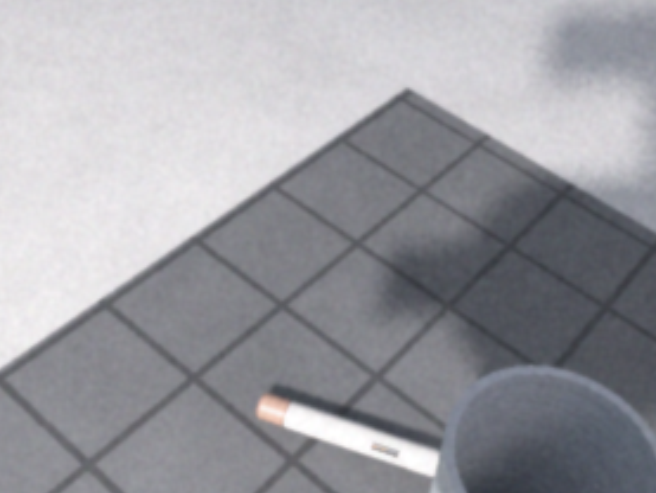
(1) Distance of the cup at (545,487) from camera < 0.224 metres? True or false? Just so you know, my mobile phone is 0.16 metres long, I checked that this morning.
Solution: False
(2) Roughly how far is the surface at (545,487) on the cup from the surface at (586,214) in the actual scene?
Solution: 0.201 metres
